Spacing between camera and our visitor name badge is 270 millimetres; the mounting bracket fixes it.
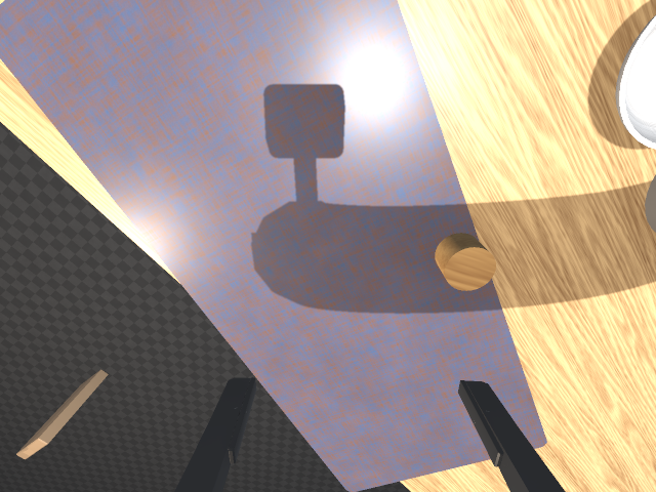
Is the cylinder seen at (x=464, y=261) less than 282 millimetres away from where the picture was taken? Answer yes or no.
yes

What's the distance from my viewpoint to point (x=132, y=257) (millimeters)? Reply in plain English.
Roughly 1349 millimetres from the viewpoint.

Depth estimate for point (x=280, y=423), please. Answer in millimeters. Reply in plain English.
I'd estimate 1762 millimetres.

